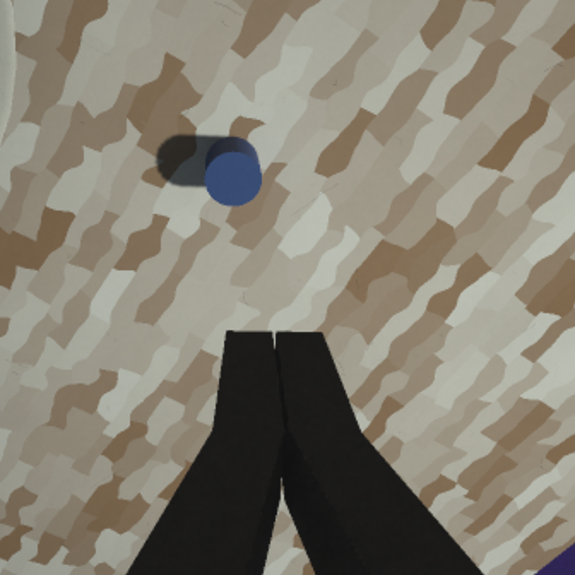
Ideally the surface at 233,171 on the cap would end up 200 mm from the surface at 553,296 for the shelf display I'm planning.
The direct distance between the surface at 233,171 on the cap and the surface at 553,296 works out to 155 mm.
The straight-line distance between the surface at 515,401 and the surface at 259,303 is 134 mm.
